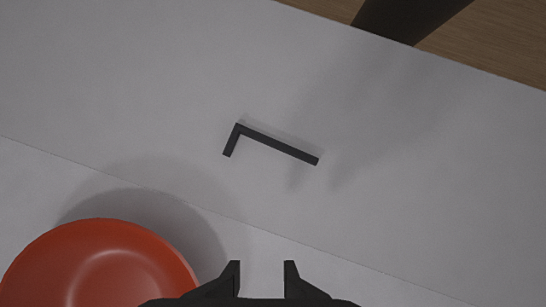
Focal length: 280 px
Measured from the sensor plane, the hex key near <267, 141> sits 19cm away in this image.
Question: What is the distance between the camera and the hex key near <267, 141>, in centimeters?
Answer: 19

